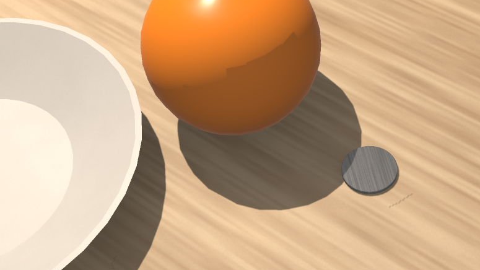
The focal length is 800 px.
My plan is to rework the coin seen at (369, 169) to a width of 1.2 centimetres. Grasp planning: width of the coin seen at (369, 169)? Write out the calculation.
Depth ≈ 35.9 cm
Edges: (341, 170), (397, 170)
Size in pixels = 397 − 341 = 56 px
Actual size = depth × size in pixels ÷ focal length = 35.9 × 56 ÷ 800 = 2.5 cm
